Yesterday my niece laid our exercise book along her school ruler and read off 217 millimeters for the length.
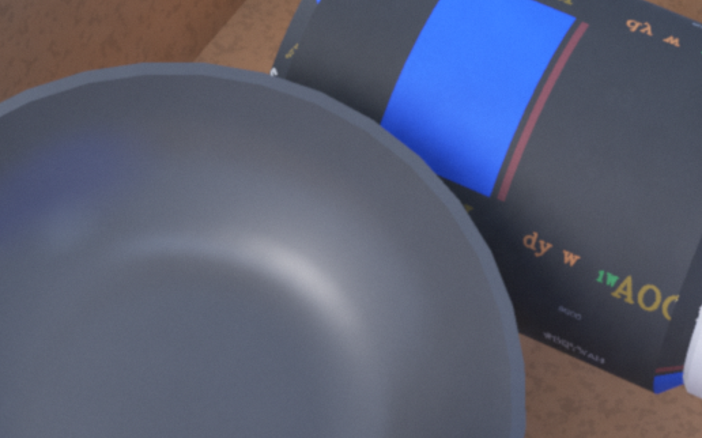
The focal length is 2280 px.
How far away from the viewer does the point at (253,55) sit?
The camera is 726 millimeters from the point at (253,55).
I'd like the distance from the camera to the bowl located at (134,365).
517 millimeters, roughly.
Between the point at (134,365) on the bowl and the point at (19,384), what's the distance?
Roughly 26 millimeters in a straight line.
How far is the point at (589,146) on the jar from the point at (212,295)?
Approximately 93 millimeters.
